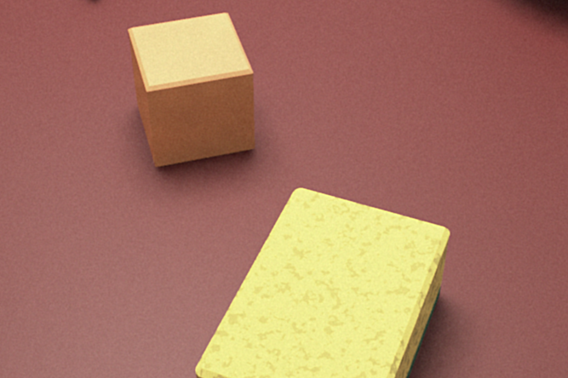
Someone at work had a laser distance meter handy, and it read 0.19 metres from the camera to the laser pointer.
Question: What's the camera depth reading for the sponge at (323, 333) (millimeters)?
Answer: Approximately 332 mm

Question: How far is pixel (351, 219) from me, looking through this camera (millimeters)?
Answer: Approximately 369 mm

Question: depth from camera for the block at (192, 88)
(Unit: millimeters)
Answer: Approximately 415 mm

